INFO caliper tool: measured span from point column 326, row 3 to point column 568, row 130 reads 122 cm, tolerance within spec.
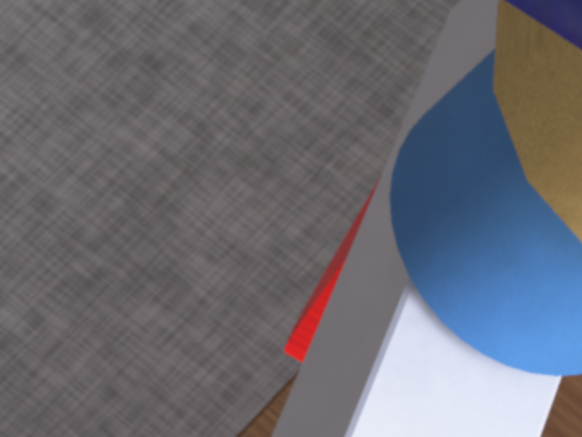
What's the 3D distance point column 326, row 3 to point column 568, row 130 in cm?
Using the given value, 122 cm.
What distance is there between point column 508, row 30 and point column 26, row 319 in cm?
114 cm
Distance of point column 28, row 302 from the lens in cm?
147 cm.
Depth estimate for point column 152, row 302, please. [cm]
The camera is 146 cm from point column 152, row 302.
